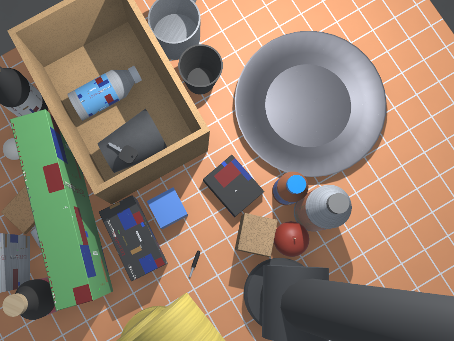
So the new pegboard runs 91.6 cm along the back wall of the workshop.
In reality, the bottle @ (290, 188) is 4.8 cm wide.
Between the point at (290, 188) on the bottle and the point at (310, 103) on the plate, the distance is 20.6 cm.
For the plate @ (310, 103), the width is 26.8 cm.
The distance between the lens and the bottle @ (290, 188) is 89.1 cm.
